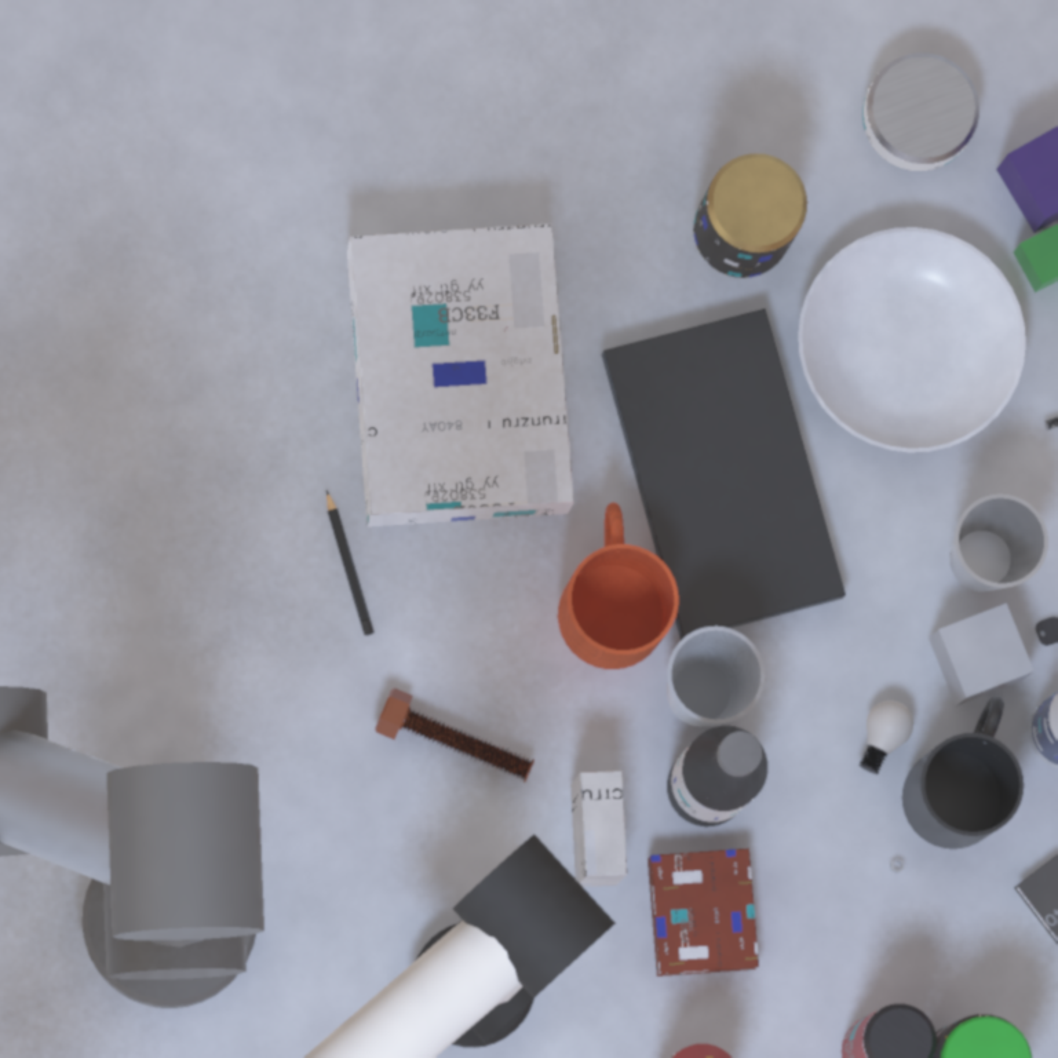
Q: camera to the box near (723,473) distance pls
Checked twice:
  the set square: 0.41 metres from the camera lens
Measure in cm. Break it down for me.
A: True size ≈ 22.4 cm
Edges: (683, 329), (763, 618)
Size in pixels = sqrt((763 - 683)^2 + (618 - 329)^2) = 300 px
Focal length ≈ 6090 px
Depth = focal length * true size / size in pixels = 6090 * 22.4 / 300 = 454.7 cm
